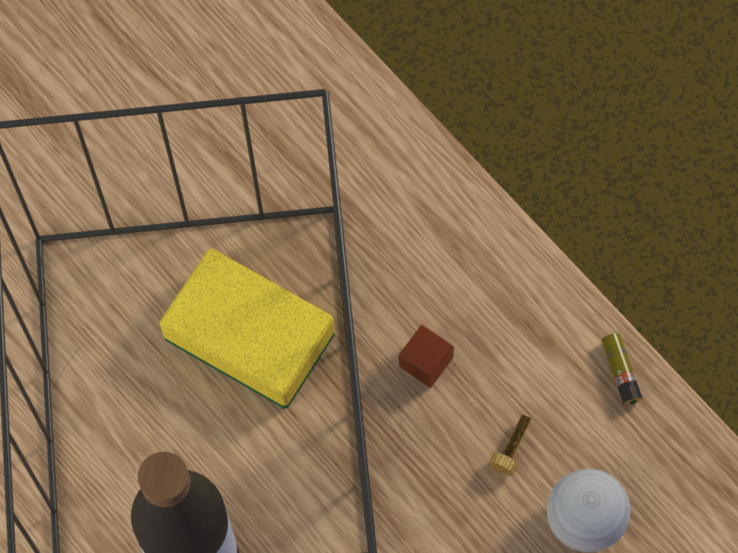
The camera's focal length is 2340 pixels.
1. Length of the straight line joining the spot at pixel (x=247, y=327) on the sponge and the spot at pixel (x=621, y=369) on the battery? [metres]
0.26 m
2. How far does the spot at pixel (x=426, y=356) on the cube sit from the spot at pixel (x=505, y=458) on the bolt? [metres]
0.09 m
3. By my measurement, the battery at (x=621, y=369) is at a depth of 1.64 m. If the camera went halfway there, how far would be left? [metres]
0.82 m
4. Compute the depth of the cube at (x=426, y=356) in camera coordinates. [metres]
1.63 m
